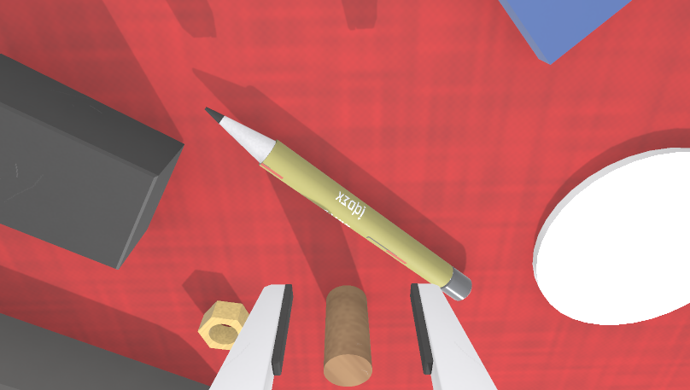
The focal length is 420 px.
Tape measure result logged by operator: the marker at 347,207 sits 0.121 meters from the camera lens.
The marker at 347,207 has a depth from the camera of 0.121 meters.
